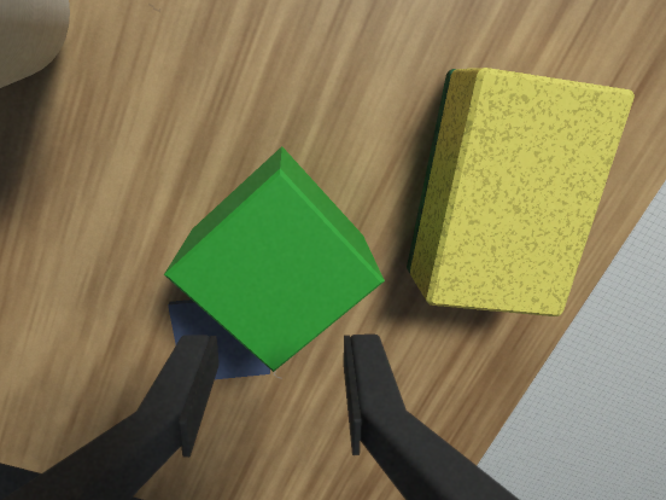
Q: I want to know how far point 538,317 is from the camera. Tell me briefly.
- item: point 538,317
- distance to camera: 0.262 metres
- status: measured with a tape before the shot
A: From what you told me, 0.262 metres.
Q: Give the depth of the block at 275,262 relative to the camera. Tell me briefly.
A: The camera is 0.175 metres from the block at 275,262.
